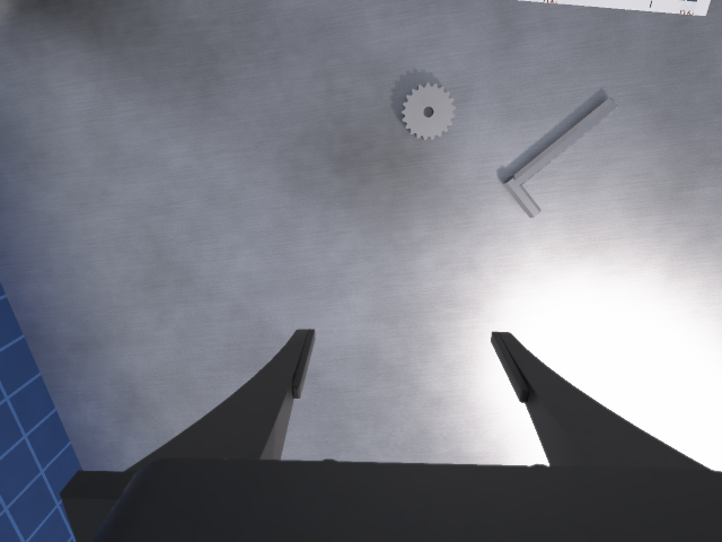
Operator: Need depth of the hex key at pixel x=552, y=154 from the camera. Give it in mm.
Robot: 256
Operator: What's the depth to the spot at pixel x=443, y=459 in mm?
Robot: 345
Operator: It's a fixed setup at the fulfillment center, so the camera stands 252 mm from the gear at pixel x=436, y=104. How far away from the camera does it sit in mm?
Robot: 252
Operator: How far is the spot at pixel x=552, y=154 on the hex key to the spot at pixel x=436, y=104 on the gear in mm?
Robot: 76
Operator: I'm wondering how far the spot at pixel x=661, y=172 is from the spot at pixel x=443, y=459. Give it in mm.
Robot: 256
